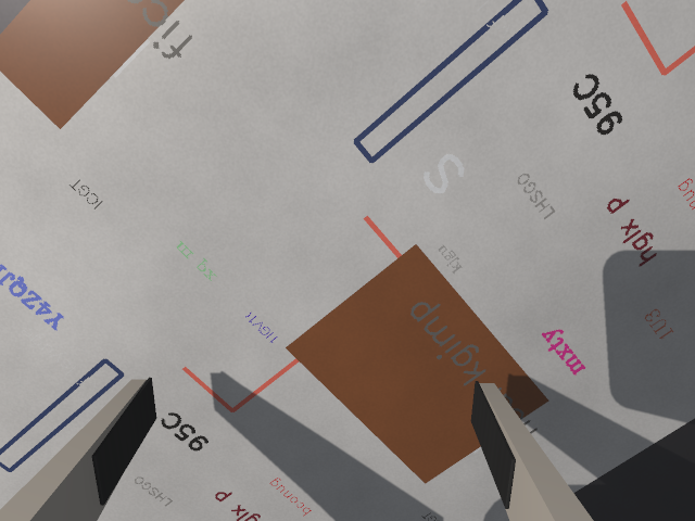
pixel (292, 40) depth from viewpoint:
11.7 cm
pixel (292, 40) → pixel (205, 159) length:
3.6 cm
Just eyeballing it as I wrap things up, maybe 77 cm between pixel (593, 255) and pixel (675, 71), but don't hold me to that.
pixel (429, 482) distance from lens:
16.2 cm
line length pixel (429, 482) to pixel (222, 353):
8.1 cm
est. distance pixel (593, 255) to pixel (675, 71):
5 cm
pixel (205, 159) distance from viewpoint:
12.5 cm
